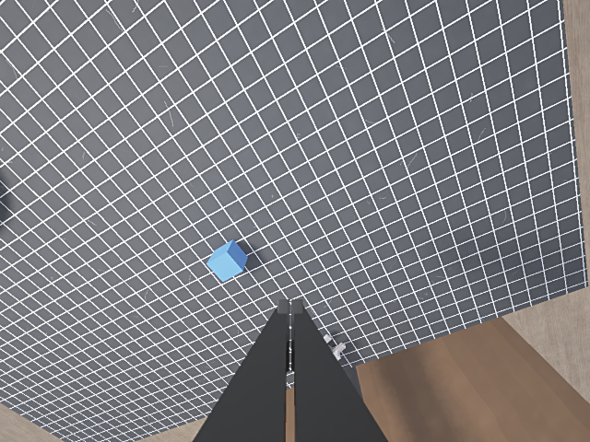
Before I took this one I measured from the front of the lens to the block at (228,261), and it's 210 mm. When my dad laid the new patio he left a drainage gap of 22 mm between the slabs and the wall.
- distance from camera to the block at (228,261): 210 mm
